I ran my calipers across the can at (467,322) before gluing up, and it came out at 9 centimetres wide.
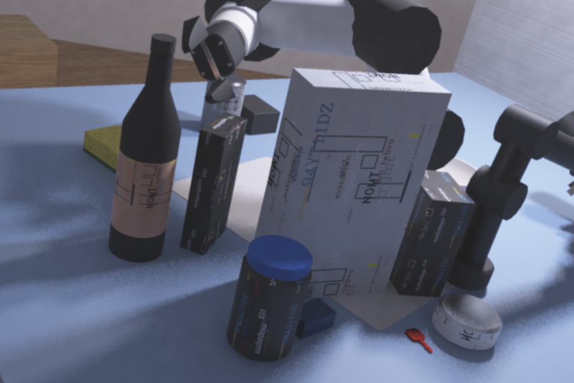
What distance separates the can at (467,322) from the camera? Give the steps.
Real span = 9.0 cm (your figure)
Edge pixels: (436, 309), (498, 334)
Span in the image = √((498 − 436)² + (334 − 309)²) = 67 px
Focal length ≈ 720 px
Distance = focal length × real span / span in the image = 720 × 9.0 / 67 = 96.7 cm
